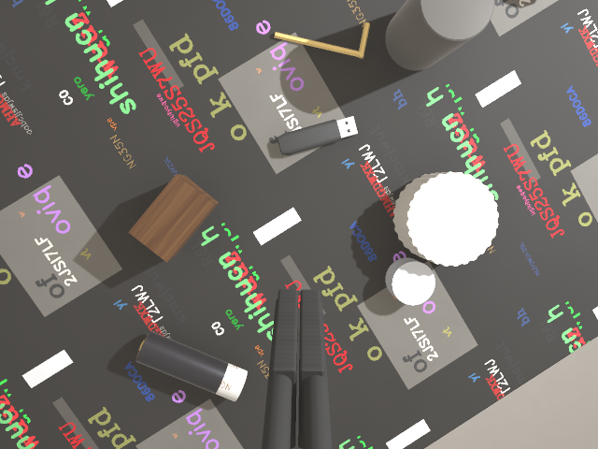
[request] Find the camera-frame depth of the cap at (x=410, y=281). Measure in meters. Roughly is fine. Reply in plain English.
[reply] It's about 0.32 metres away.
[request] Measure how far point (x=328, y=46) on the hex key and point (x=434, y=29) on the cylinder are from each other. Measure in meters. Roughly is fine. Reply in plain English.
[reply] It's about 0.08 metres.
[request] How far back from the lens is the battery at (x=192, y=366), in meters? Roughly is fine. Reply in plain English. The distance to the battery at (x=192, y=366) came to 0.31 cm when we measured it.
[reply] I think there's been a mix-up: it looks like 0.31 metres, not 0.31 cm.
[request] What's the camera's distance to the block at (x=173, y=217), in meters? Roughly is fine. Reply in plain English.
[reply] I'd estimate 0.28 metres.
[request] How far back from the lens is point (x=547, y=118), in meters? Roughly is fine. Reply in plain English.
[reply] Somewhere near 0.34 metres.
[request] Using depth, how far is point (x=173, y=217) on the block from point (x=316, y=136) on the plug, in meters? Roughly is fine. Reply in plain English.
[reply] Approximately 0.11 metres.
